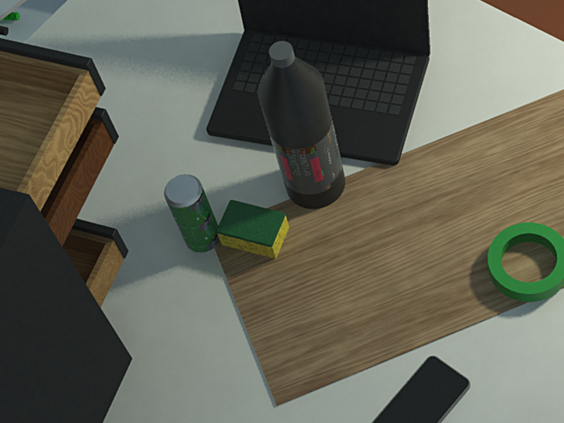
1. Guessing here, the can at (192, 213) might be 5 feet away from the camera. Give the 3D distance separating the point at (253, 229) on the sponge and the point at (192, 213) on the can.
Around 0.3 feet
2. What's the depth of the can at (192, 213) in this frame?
Around 5.7 feet
